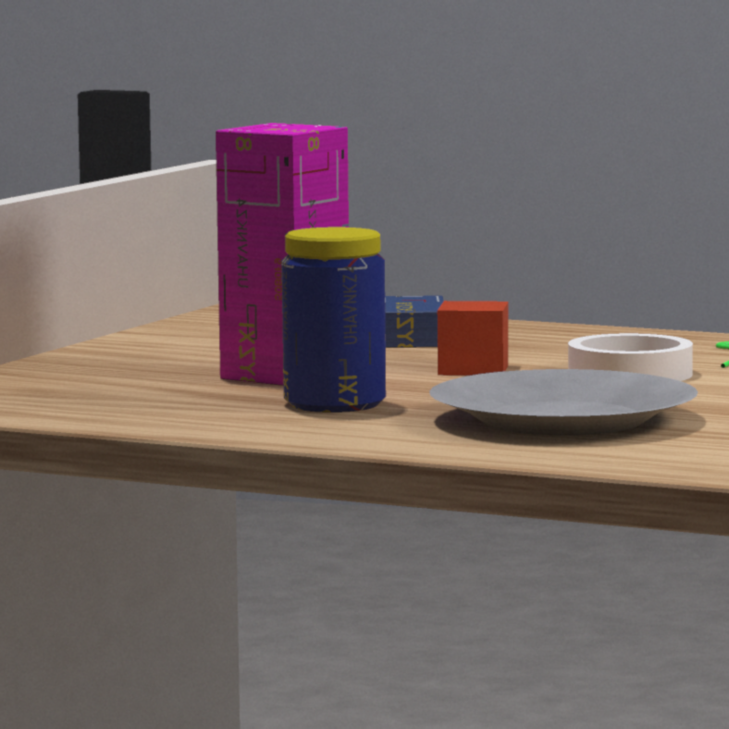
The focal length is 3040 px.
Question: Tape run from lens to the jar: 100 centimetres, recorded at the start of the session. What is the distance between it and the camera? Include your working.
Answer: Distance from the camera: about 100.0 cm (as stated)
No estimate is needed, so the answer is 100.0 cm.
